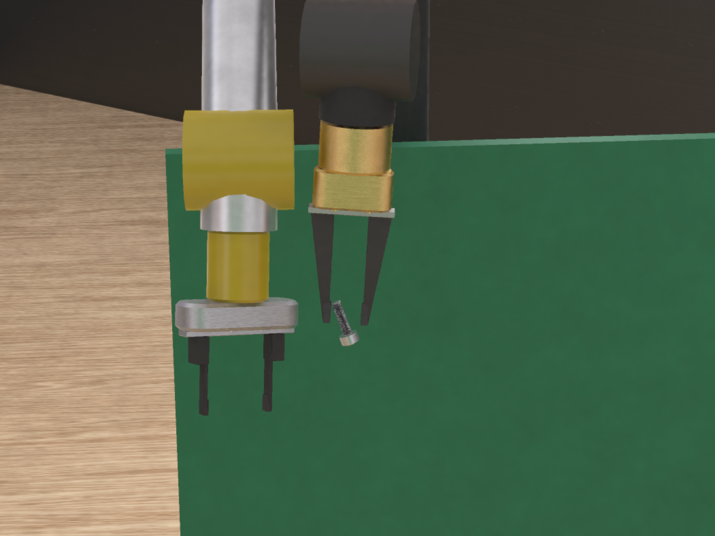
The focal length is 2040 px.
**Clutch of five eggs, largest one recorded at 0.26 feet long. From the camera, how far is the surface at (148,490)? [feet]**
14 feet

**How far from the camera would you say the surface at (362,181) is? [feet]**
7 feet

